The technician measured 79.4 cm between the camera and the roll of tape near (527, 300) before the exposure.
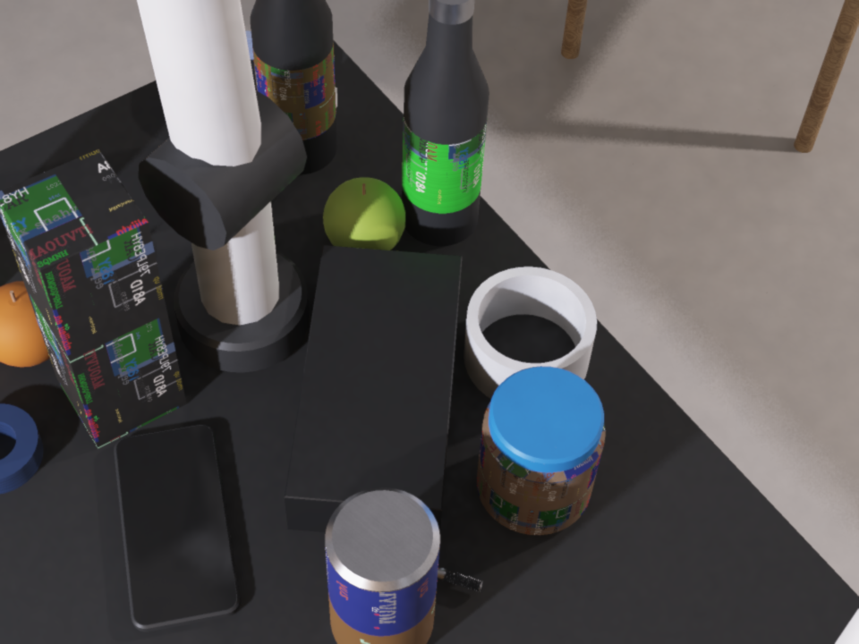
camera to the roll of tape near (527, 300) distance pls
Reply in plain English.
The roll of tape near (527, 300) sits 79.4 cm from the camera.
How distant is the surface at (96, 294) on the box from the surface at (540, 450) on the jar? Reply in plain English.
The surface at (540, 450) on the jar and the surface at (96, 294) on the box are 22 cm apart.
